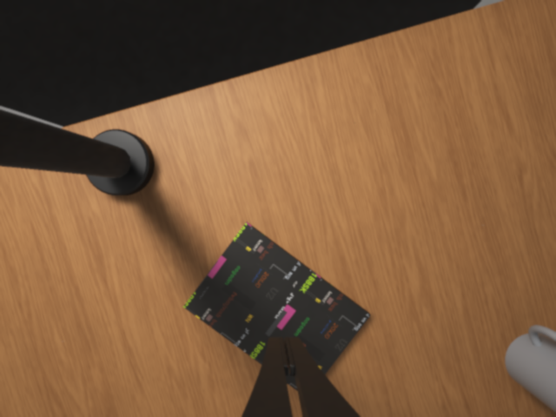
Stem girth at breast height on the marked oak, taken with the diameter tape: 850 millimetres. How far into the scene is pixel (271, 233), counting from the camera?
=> about 419 millimetres
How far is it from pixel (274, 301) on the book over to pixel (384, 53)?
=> about 378 millimetres
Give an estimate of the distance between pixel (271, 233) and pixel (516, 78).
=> about 403 millimetres
